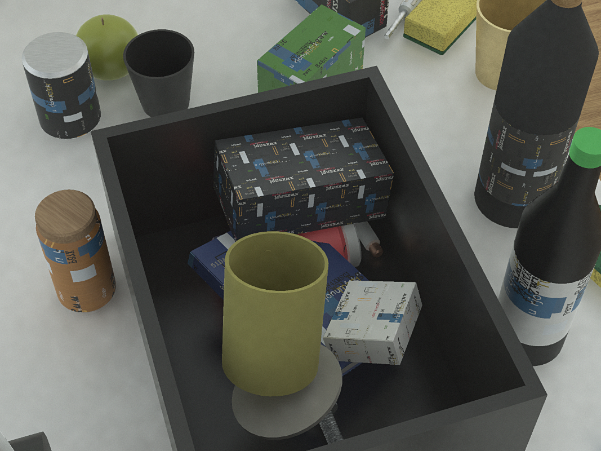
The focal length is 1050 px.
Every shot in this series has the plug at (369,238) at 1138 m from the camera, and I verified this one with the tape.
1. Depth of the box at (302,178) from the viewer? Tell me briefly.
Maybe 1030 mm.
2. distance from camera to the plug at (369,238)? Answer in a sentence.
I think there's been a mix-up: it looks like 1138 mm, not 1138 m.
